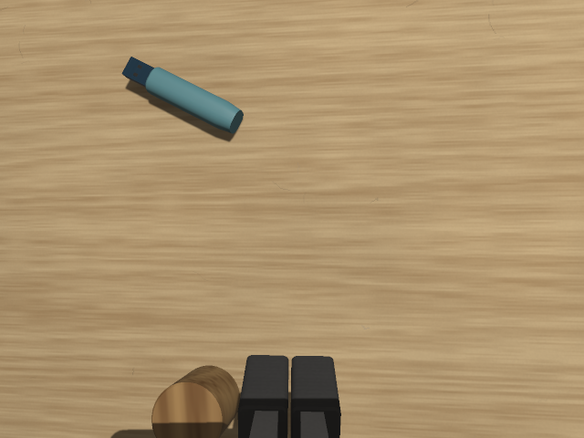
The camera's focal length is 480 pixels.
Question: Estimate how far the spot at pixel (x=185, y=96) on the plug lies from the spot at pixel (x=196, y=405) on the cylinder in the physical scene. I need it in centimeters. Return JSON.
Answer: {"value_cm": 11.3}

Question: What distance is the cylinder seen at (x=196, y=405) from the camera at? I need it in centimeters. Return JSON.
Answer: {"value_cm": 16}

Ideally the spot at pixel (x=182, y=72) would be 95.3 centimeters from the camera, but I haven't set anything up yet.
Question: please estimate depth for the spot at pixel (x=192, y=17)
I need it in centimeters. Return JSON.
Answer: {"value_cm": 20.1}

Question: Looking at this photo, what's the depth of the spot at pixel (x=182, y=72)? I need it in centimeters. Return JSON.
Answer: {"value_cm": 20}

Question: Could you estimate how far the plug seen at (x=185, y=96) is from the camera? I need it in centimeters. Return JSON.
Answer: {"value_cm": 18.6}

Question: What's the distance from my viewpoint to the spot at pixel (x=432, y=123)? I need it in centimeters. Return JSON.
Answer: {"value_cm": 18.5}

